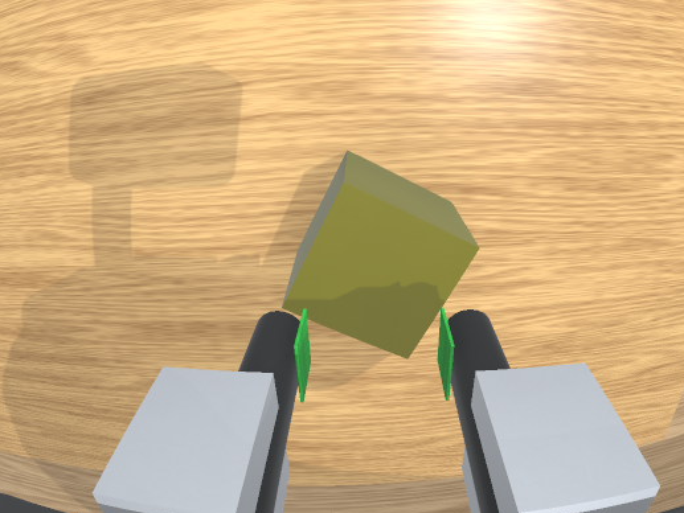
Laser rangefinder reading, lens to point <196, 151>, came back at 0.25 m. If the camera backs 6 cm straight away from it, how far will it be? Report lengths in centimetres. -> 31 cm
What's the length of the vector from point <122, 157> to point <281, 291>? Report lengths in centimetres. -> About 12.4 cm
